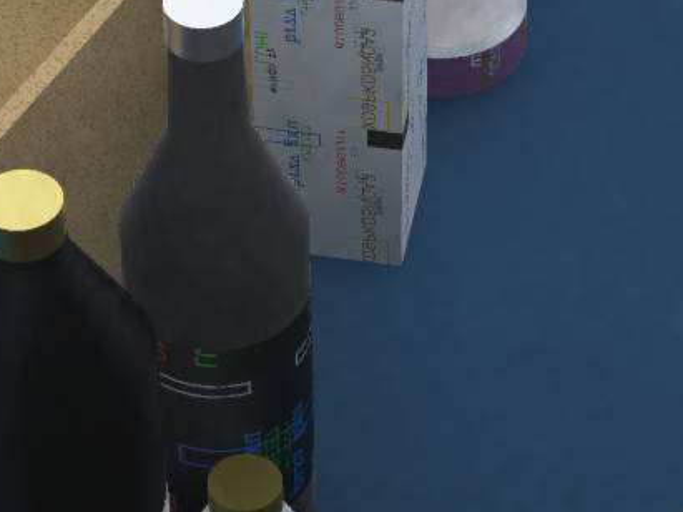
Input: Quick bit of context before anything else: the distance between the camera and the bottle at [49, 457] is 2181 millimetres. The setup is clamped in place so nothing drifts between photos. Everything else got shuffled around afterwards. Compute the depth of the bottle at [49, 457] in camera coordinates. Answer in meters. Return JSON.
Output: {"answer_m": 2.181}
